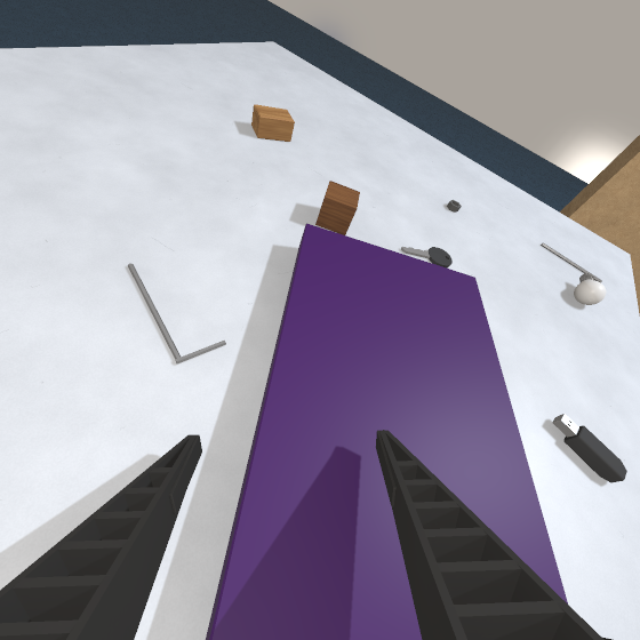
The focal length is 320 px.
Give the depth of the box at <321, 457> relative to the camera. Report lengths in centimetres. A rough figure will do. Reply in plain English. Roughly 14 cm.
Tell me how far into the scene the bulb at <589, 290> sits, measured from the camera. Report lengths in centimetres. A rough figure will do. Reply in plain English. The depth is 31 cm.
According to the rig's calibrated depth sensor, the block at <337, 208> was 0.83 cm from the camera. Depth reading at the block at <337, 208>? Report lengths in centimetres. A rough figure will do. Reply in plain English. It looks closer to 26 cm, so I'd double-check that 0.83 cm.
